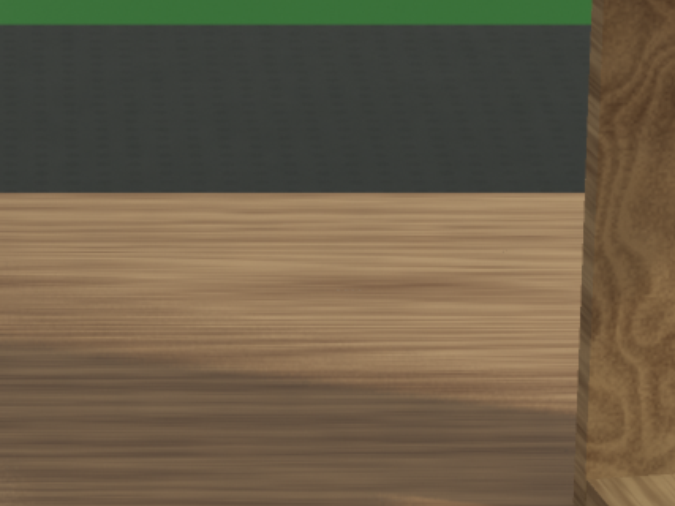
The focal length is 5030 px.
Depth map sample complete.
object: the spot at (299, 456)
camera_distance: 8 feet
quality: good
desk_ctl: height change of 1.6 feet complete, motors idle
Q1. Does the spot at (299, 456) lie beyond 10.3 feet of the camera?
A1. no

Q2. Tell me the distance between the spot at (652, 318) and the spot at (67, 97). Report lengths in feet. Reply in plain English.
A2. It comes to 17.7 feet.

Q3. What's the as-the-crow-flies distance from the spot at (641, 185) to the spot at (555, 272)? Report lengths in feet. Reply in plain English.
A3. It comes to 1.3 feet.

